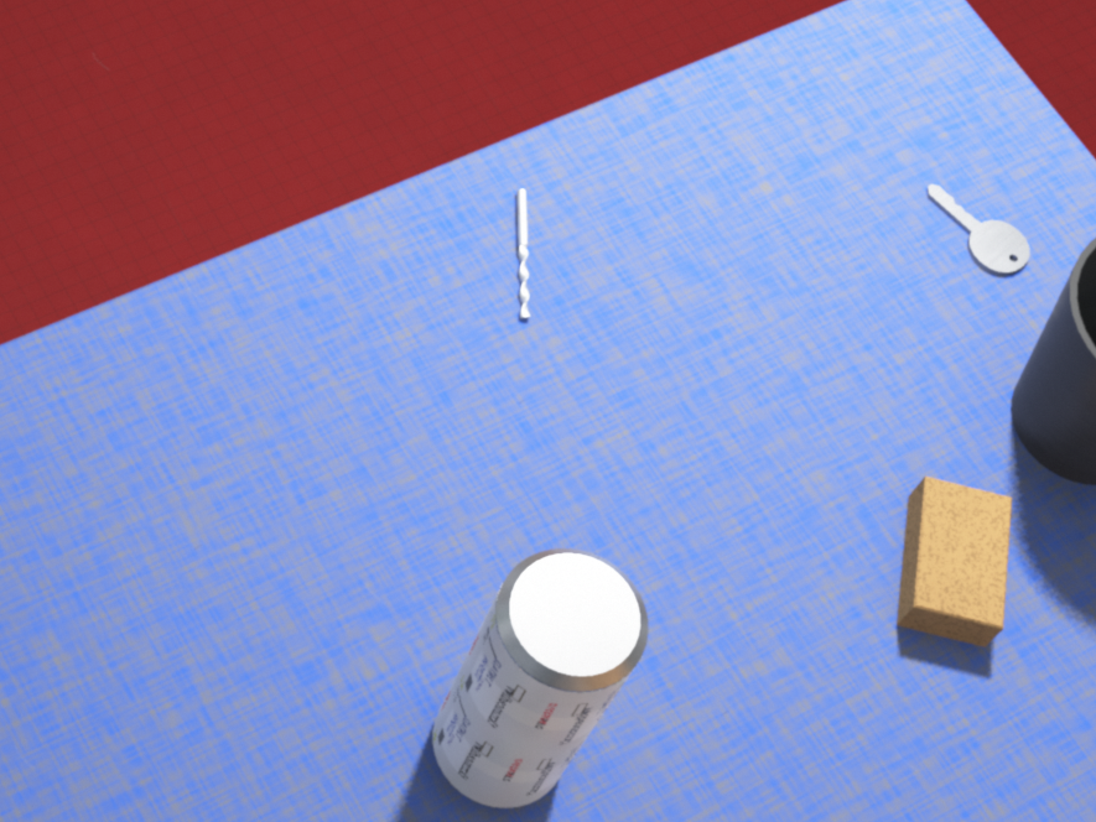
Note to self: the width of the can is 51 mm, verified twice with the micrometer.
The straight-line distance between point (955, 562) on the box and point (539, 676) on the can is 251 mm.
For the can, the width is 51 mm.
